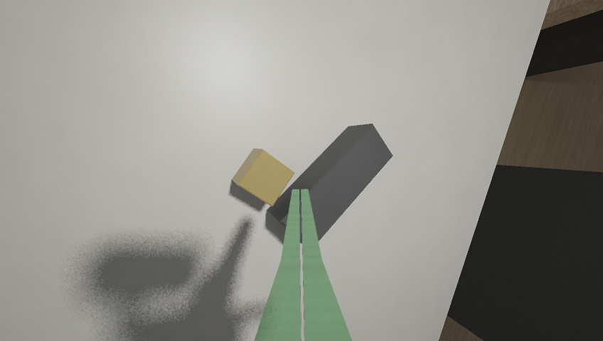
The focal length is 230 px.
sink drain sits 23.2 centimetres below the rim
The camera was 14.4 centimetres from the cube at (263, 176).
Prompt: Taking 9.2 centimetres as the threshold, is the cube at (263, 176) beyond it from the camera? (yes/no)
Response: yes

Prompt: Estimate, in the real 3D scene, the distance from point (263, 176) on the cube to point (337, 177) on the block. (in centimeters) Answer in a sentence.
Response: In the real scene, point (263, 176) on the cube and point (337, 177) on the block are separated by 5.1 centimetres, point to point.

